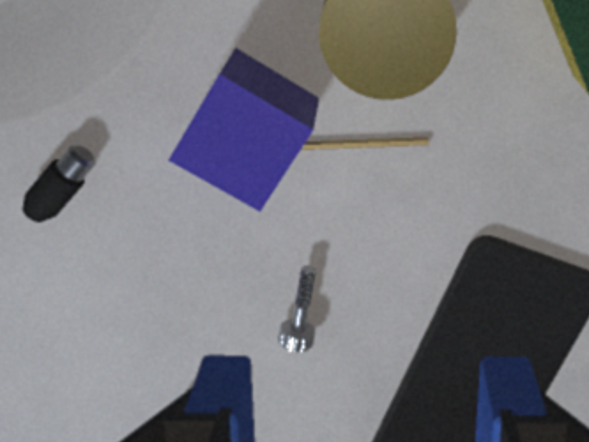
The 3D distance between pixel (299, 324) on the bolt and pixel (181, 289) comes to 66 mm.
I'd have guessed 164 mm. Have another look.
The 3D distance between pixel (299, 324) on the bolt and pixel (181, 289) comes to 66 mm.
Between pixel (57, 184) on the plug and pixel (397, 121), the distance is 165 mm.
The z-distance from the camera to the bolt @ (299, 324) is 435 mm.
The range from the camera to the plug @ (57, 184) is 406 mm.
